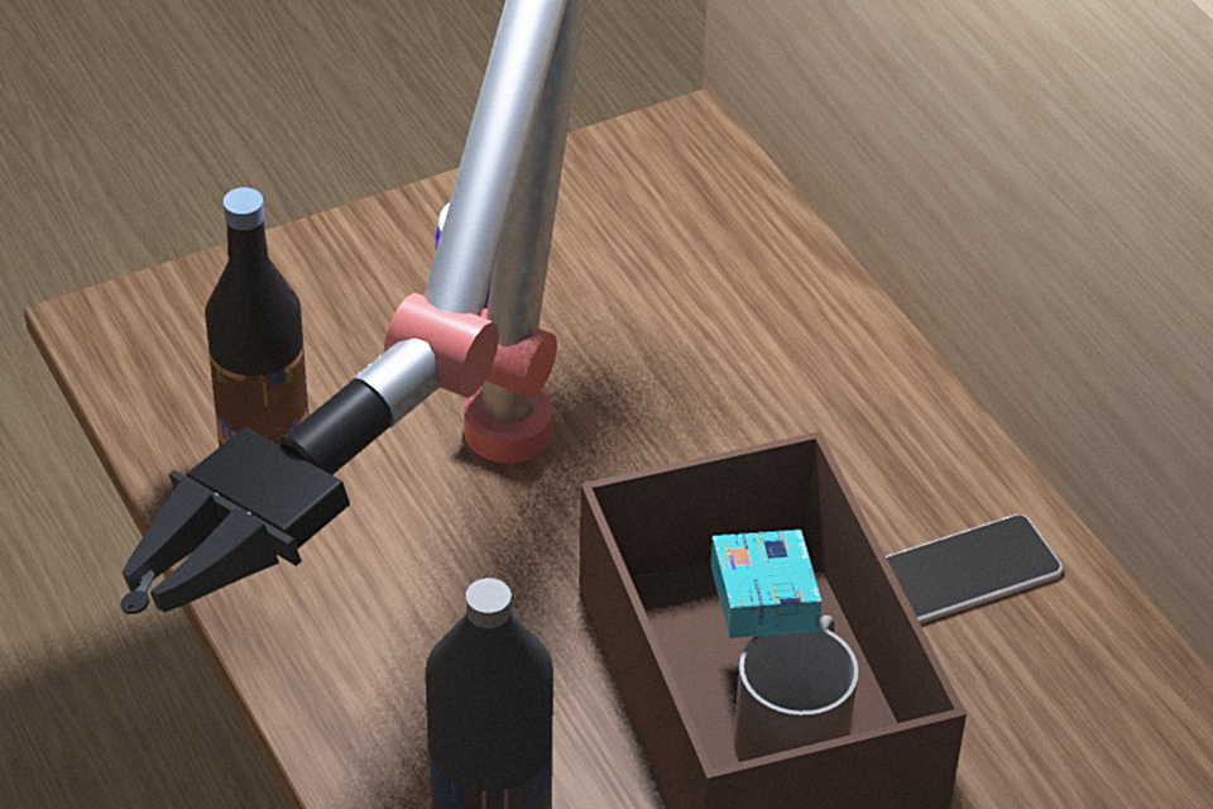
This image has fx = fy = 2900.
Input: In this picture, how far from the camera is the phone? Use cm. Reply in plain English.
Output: Roughly 236 centimetres from the viewpoint.
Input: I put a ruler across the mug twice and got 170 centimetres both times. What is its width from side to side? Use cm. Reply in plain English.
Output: I think there's been a mix-up: it looks like 10 centimetres, not 170 centimetres.
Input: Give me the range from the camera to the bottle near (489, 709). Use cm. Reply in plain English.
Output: I'd estimate 195 centimetres.
